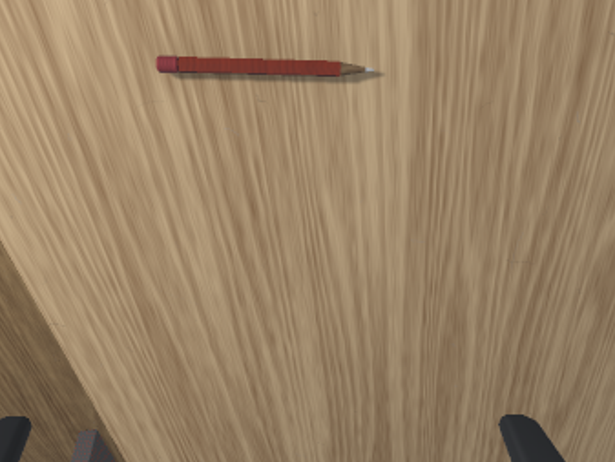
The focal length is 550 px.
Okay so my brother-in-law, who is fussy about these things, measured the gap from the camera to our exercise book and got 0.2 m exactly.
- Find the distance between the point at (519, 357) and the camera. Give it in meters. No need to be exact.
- approx. 0.44 m
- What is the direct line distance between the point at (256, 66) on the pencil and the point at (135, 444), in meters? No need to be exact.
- approx. 0.36 m
